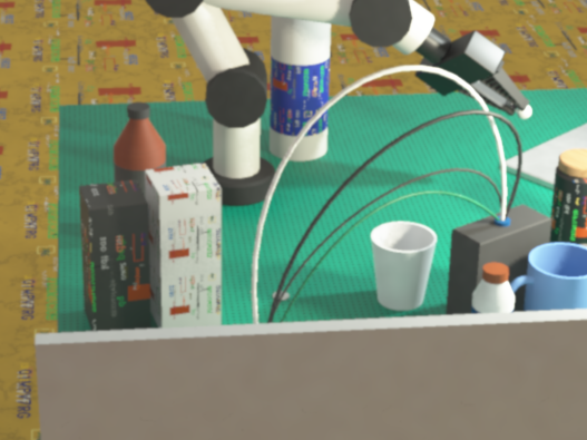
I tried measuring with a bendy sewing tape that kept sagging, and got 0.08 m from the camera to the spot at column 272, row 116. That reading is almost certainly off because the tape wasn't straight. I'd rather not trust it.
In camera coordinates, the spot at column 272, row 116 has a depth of 2.48 m.
